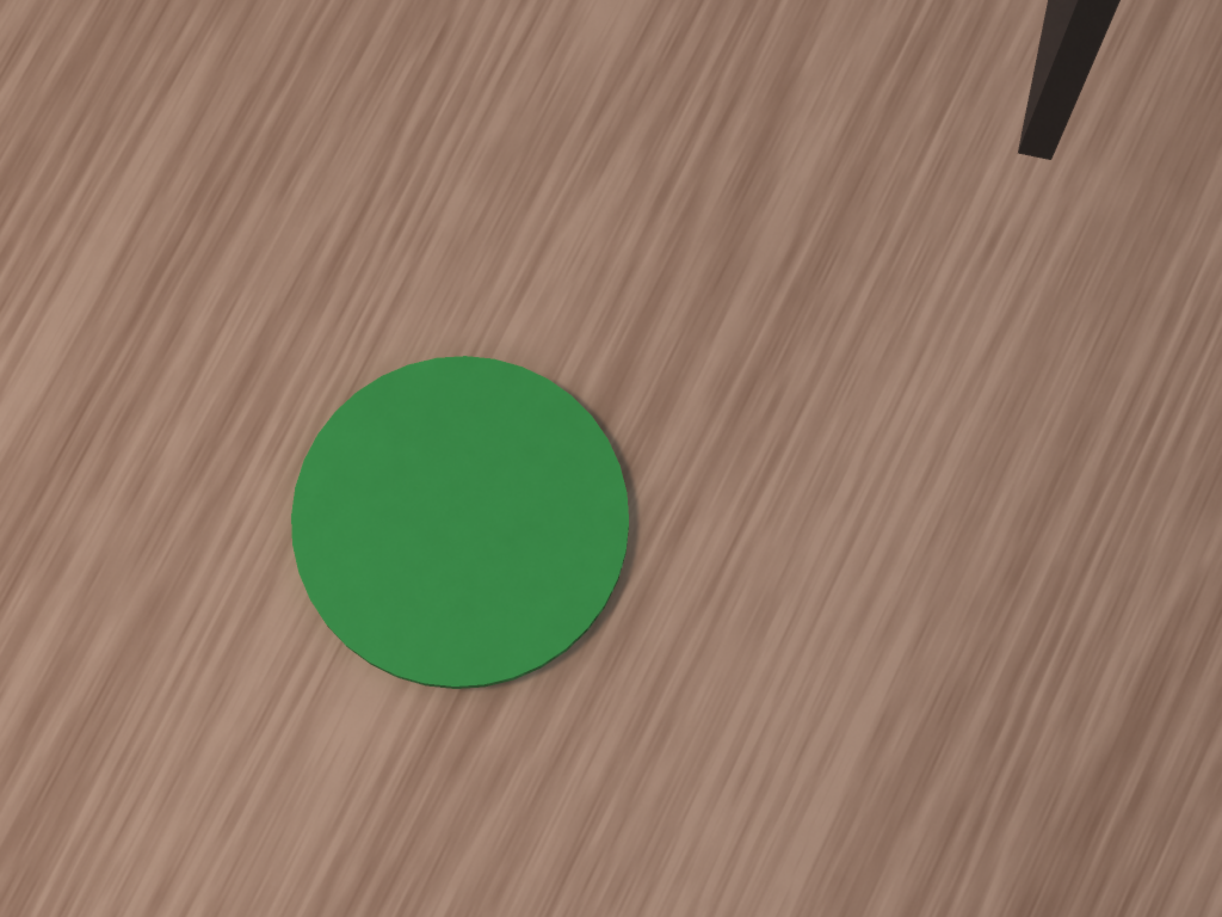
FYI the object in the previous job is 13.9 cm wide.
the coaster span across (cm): 8.7
